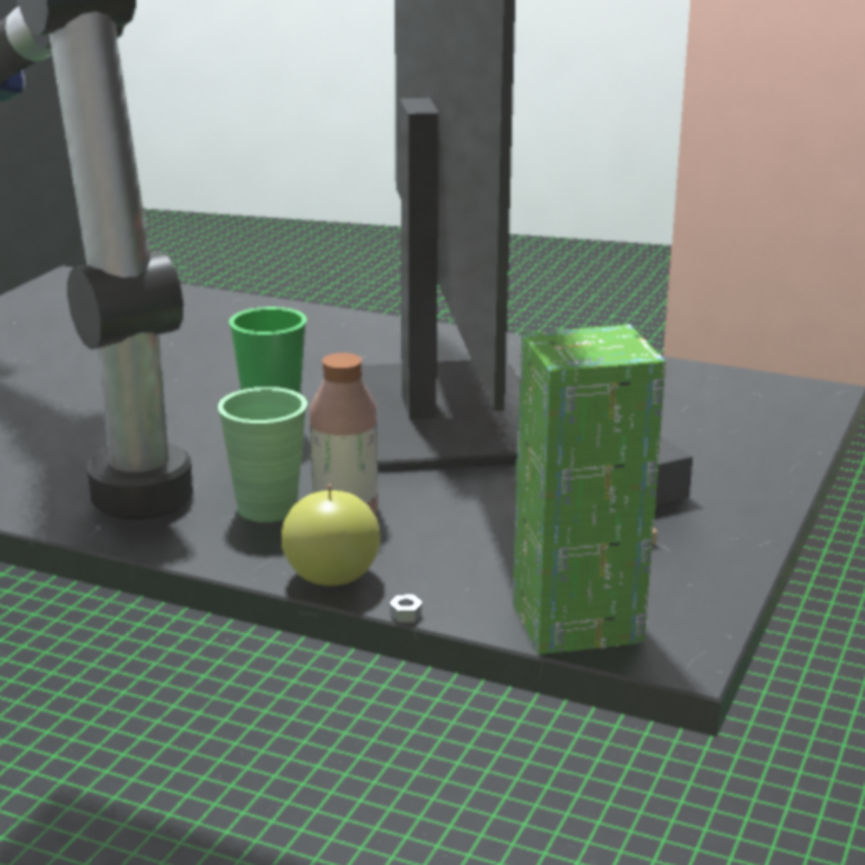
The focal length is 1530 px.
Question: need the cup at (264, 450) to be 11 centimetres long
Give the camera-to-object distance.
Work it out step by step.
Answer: Actual span ≈ 10.7 cm
Opposite edges: (262, 388), (262, 521)
Span in pixels = 521 - 388 = 133 px
Depth = focal length * actual span / span in pixels = 1530 * 10.7 / 133 = 123.1 cm
